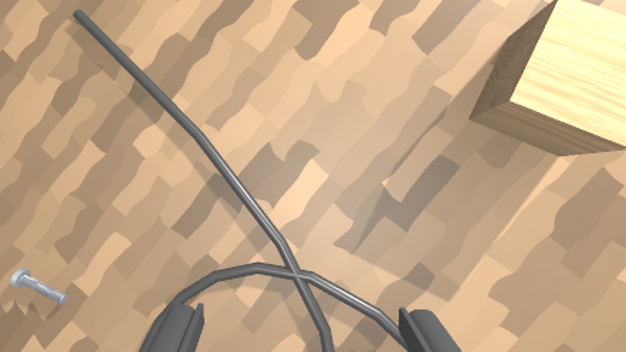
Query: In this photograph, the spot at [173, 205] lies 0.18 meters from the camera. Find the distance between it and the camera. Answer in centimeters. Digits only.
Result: 18
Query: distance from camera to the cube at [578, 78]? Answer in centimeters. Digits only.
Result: 13.3
